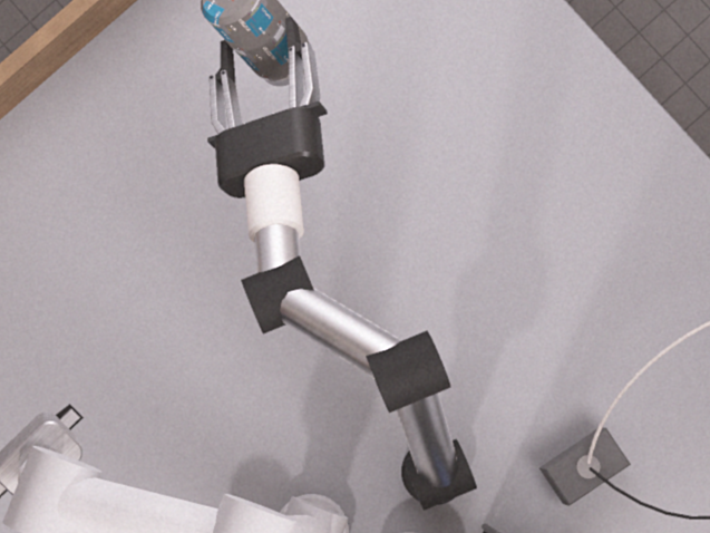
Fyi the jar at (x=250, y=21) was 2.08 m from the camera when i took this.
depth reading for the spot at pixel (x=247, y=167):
2.03 m
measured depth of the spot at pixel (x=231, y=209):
2.39 m
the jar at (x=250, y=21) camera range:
2.08 m
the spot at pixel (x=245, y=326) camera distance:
2.38 m
